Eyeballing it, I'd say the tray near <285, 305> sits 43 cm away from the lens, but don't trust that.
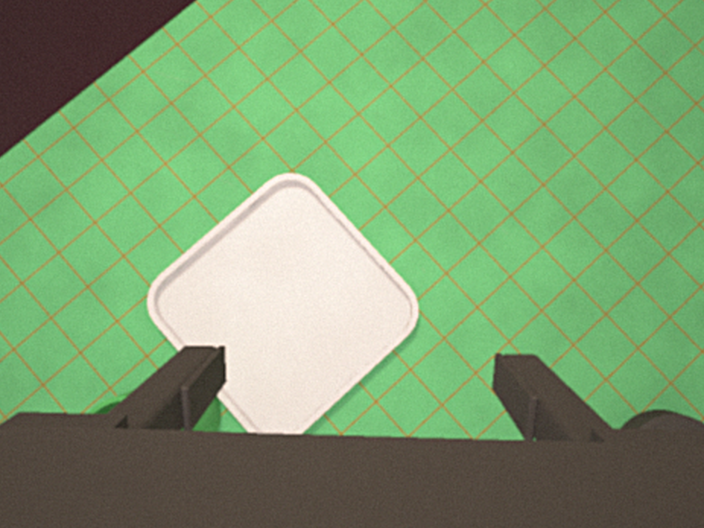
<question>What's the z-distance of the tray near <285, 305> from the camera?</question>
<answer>35.5 cm.</answer>
